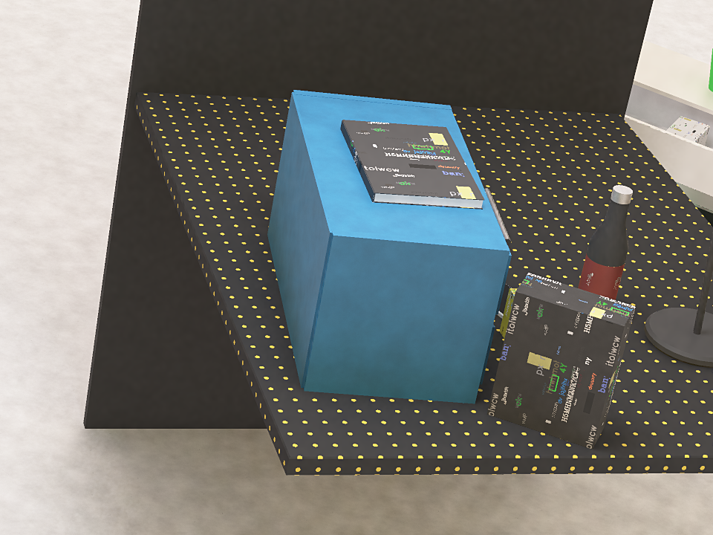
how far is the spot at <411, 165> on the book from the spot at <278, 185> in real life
~0.32 m
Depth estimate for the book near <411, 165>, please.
~3.27 m
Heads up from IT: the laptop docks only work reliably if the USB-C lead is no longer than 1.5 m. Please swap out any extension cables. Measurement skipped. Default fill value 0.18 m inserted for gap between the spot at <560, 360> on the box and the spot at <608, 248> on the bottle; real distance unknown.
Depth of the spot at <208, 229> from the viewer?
~3.57 m
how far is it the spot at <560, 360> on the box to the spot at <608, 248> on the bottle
~0.34 m
